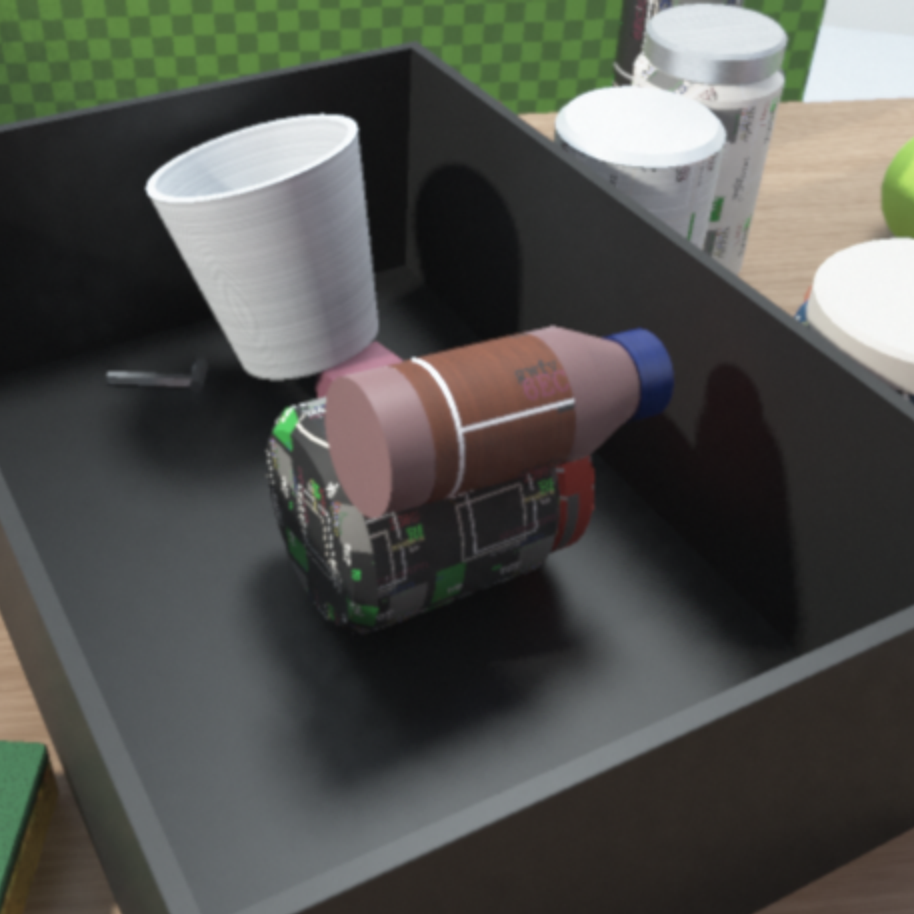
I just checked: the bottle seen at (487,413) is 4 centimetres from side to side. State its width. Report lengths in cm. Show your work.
True size: about 4.0 cm (given)
Answer: 4.0 cm
